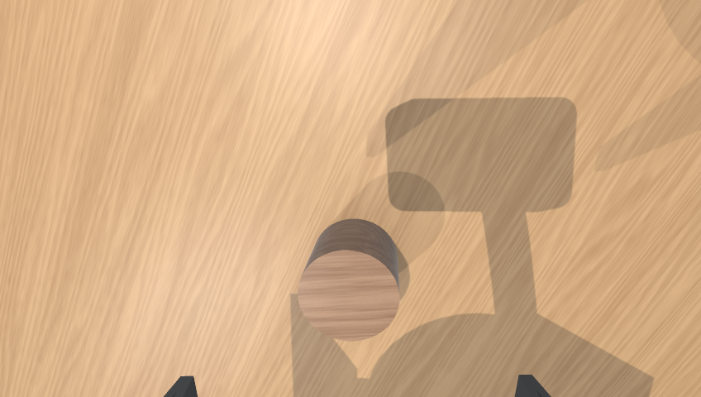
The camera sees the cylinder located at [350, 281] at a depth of 15 cm.
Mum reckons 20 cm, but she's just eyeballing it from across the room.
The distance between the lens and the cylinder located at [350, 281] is 15 cm.
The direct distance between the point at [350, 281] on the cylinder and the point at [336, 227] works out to 3 cm.
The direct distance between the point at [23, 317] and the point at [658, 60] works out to 32 cm.
